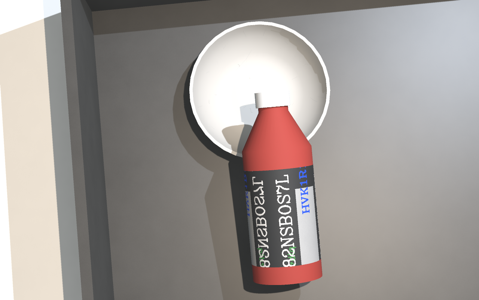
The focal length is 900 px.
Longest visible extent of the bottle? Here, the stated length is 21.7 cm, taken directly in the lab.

21.7 cm.

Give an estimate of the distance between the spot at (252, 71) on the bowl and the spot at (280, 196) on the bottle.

20.4 cm.

